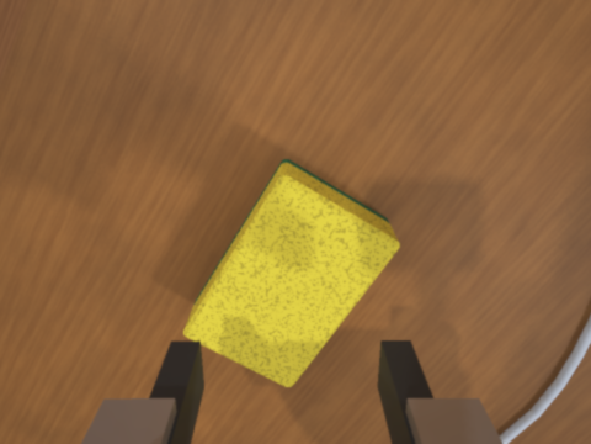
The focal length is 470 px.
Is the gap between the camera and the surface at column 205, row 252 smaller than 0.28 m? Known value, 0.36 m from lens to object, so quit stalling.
no

